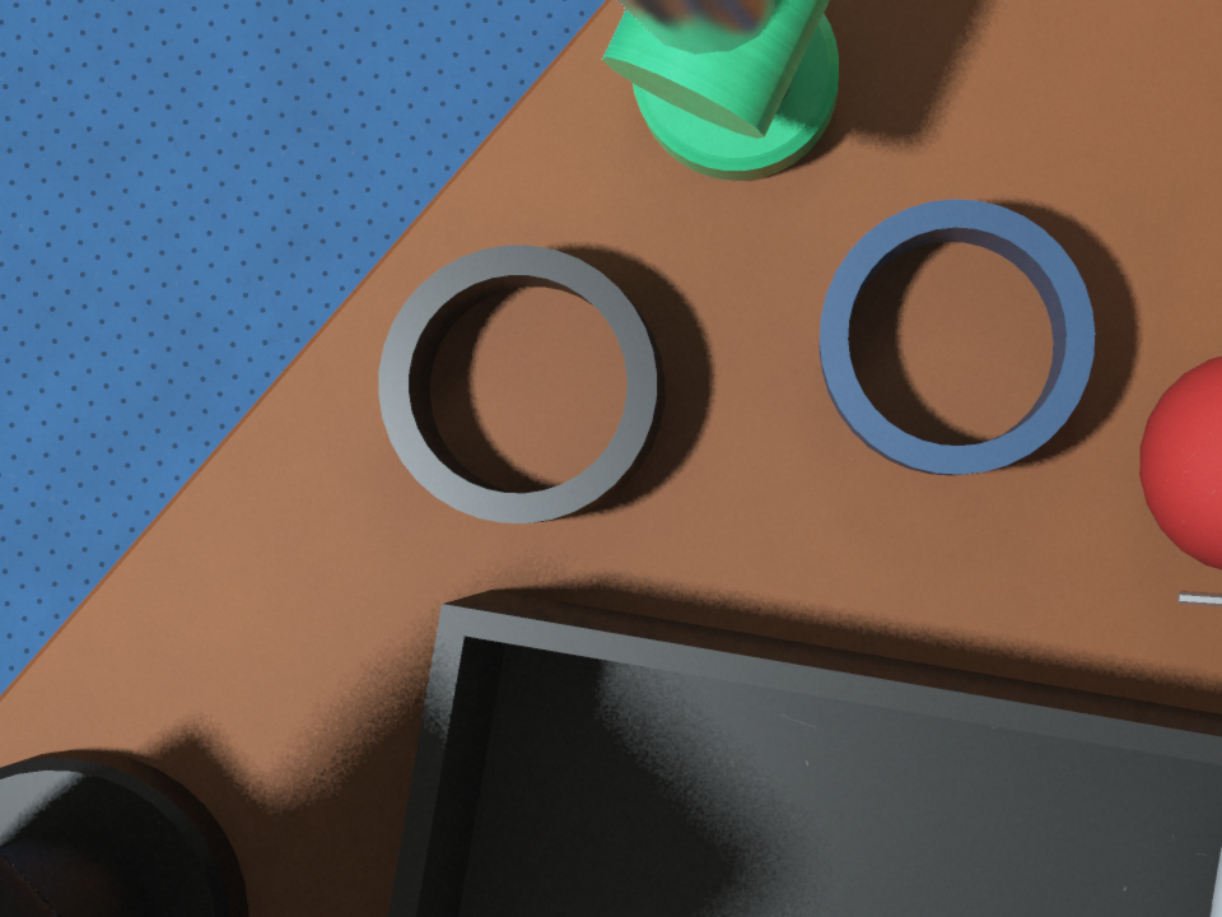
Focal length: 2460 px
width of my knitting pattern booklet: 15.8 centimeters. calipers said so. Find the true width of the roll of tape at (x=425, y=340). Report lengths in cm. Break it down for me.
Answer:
Distance ≈ 85.4 cm
Edge pixels: (380, 378), (663, 391)
Size in pixels = sqrt((663 - 380)^2 + (391 - 378)^2) = 283 px
True size = distance * size in pixels / focal length = 85.4 * 283 / 2460 = 9.8 cm
